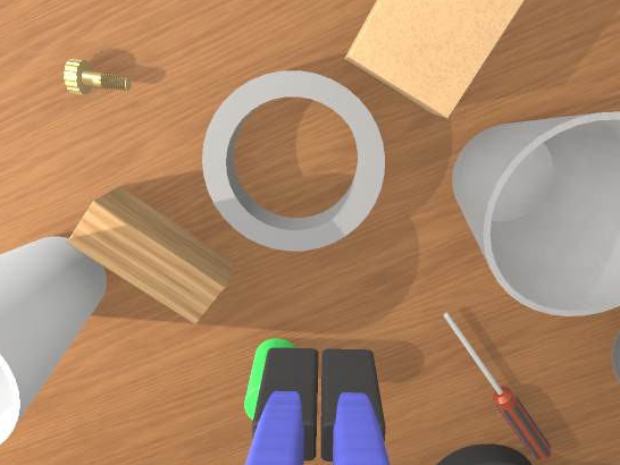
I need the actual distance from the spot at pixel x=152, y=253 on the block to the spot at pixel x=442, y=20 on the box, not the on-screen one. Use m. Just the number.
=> 0.195
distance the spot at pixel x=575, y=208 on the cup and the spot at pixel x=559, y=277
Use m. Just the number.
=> 0.051
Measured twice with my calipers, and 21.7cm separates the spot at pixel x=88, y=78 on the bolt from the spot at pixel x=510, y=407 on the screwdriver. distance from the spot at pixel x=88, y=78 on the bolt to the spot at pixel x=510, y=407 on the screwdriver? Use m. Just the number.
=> 0.217
